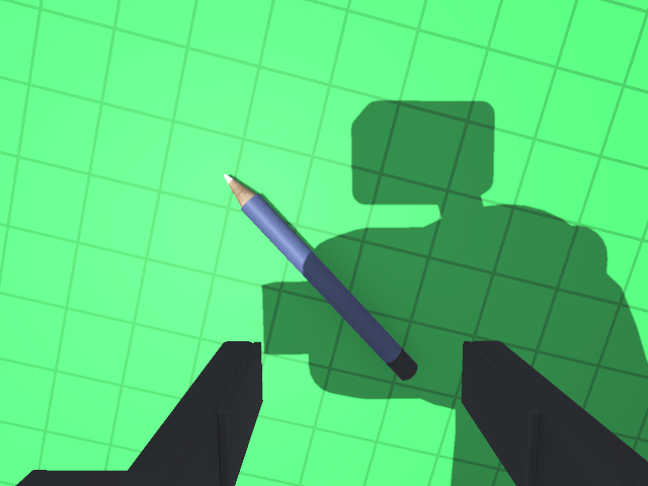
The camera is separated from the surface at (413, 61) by 15.8 centimetres.
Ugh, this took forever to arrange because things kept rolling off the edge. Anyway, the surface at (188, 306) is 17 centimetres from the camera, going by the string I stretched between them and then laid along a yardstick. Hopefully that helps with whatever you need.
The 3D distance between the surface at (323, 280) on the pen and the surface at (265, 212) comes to 3.8 centimetres.
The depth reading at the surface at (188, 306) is 17 centimetres.
